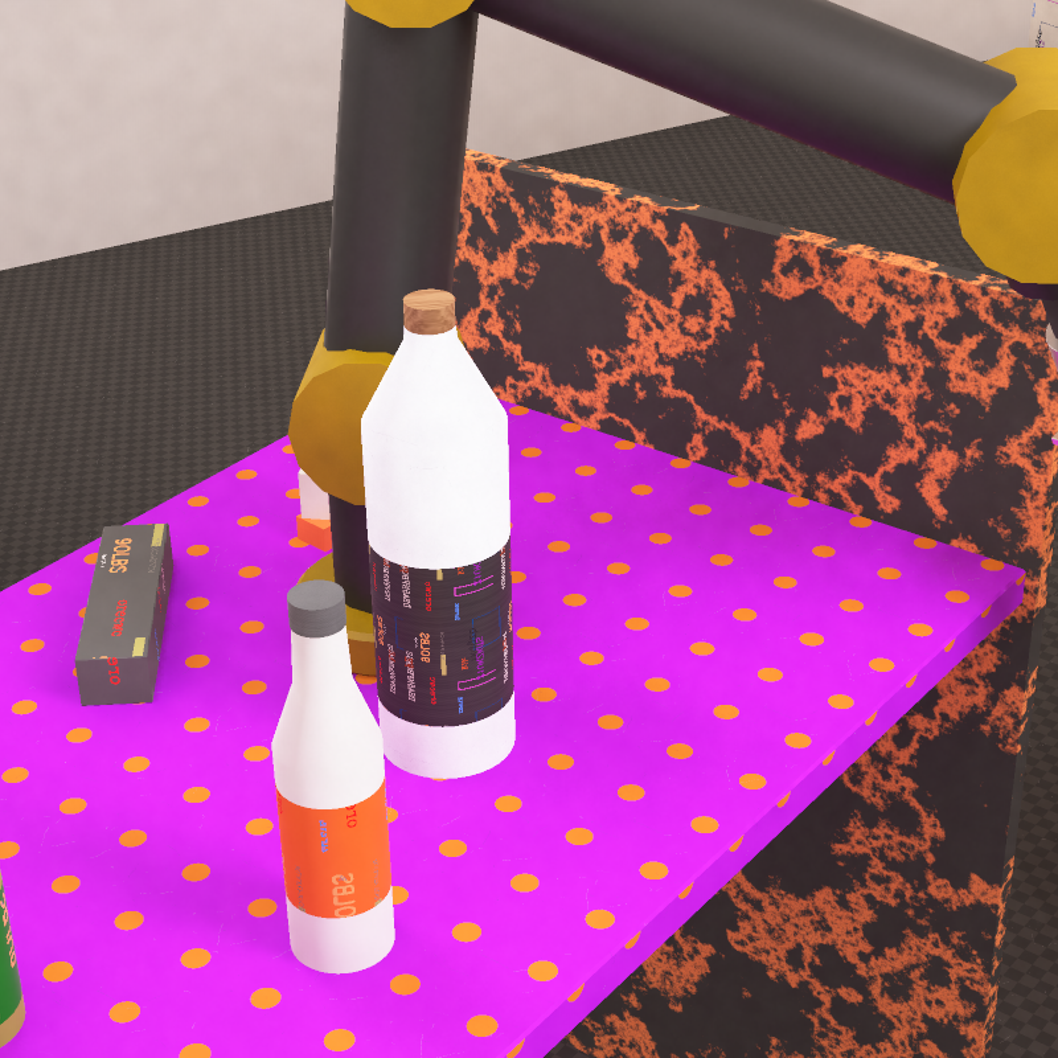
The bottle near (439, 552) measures 9 centimeters across.
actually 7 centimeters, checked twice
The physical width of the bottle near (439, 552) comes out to 7 centimeters.
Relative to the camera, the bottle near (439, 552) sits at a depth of 103 centimeters.
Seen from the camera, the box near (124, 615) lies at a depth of 118 centimeters.
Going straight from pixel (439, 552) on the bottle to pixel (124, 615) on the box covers 24 centimeters.
